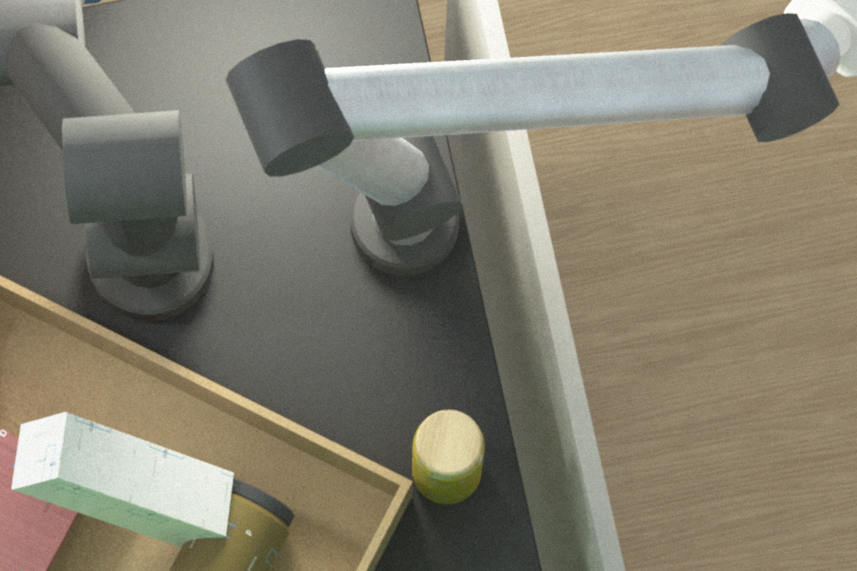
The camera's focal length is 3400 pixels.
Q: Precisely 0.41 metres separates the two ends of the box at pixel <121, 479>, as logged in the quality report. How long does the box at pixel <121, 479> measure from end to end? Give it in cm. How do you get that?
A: Physical size = 41.0 cm (given)
So the length is 41.0 cm.
